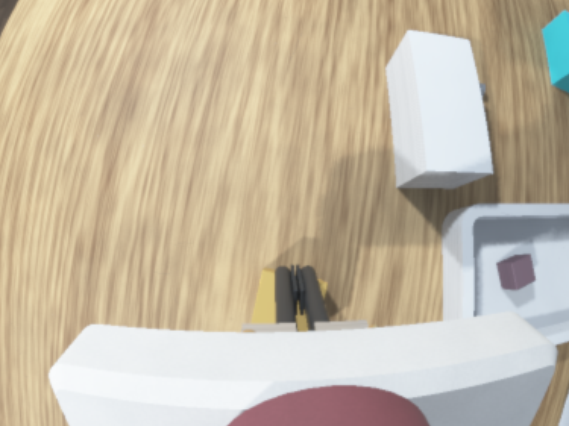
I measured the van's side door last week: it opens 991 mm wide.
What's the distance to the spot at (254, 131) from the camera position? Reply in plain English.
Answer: It's 218 mm away.
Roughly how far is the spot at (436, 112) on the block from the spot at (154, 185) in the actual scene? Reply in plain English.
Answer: Estimated: 173 mm.
